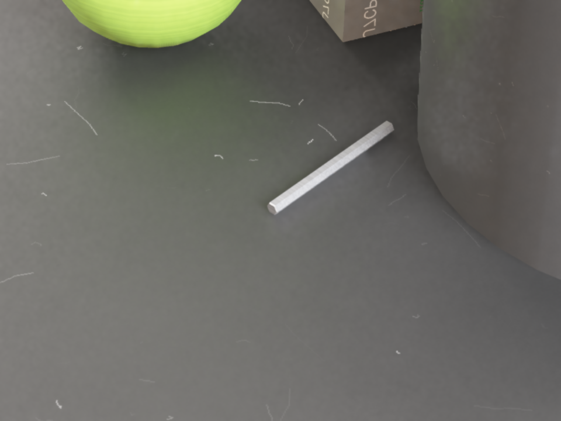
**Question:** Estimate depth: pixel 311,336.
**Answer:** Approximately 68 centimetres.

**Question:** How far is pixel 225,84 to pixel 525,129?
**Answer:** Approximately 15.3 centimetres.

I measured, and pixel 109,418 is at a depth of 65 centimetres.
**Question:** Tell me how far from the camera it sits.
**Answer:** 65 centimetres.

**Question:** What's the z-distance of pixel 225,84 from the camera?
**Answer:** Approximately 78.9 centimetres.

